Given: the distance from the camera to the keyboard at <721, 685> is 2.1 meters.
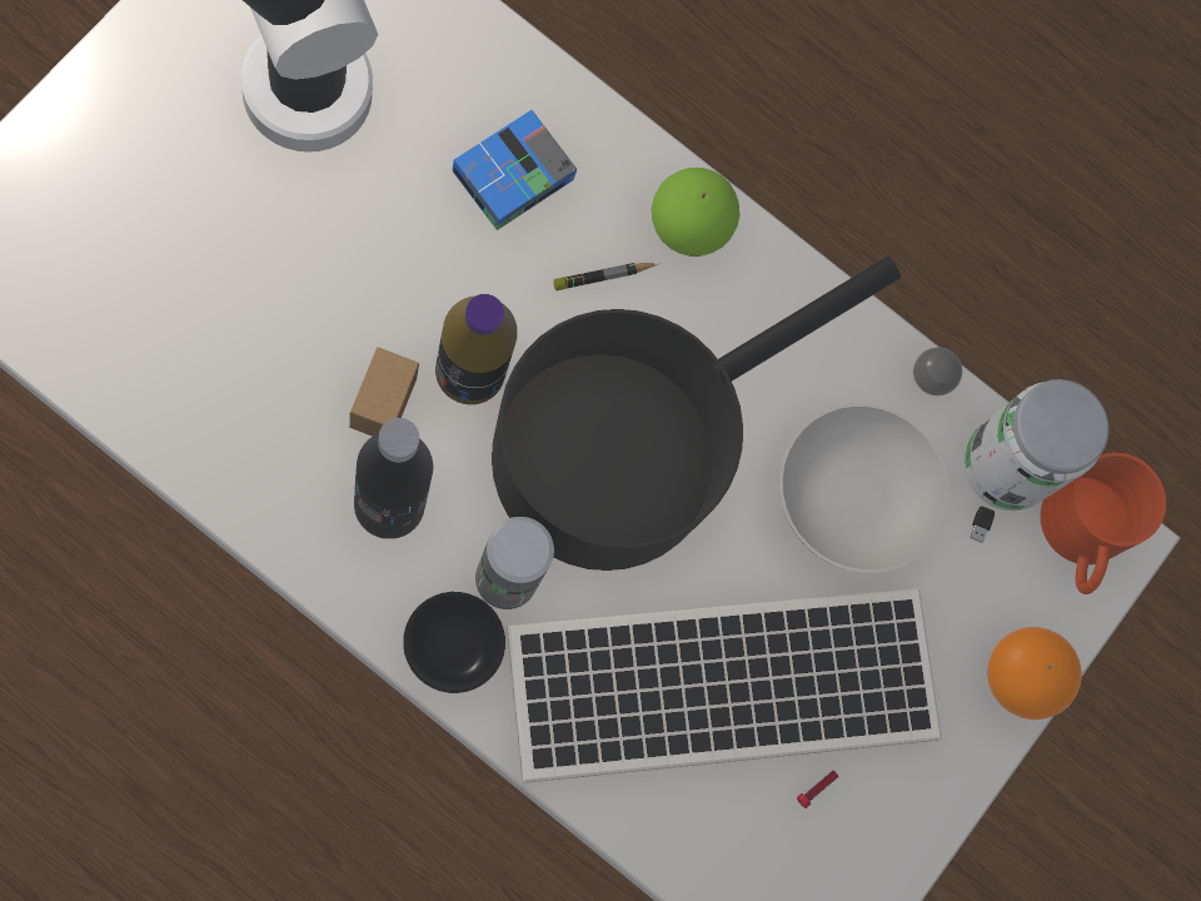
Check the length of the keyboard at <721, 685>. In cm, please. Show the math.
Distance ≈ 210.0 cm (your figure)
Edges: (514, 704), (930, 662)
Apparent size = √((930 − 514)² + (704 − 662)²) = 418 px
Focal length ≈ 2050 px
Real size = distance × apparent size / focal length = 210.0 × 418 / 2050 = 42.8 cm
